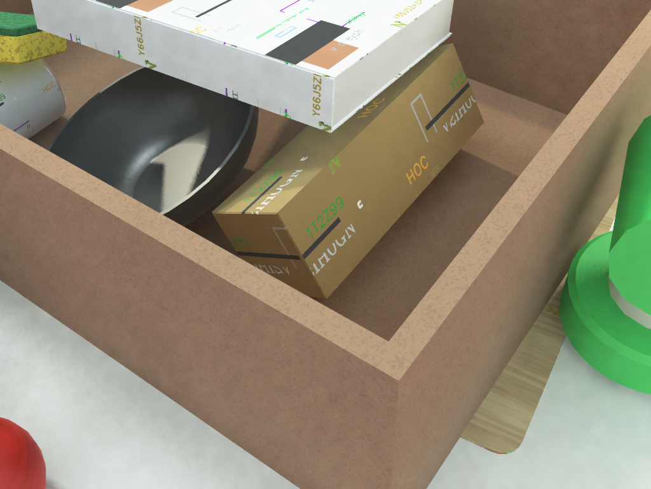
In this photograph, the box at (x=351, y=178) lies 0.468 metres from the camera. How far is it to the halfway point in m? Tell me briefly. It works out to 0.234 m.
